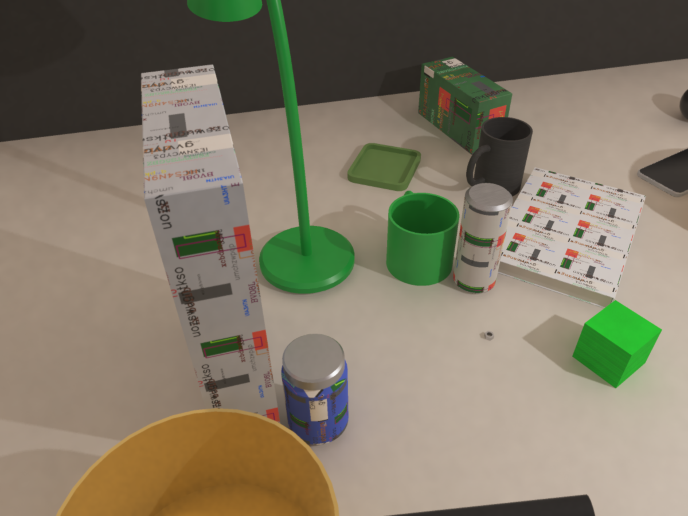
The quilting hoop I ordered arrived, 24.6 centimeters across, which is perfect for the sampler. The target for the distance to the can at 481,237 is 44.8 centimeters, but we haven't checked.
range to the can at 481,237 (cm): 66.7
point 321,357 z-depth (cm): 52.8
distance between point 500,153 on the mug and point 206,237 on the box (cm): 55.4
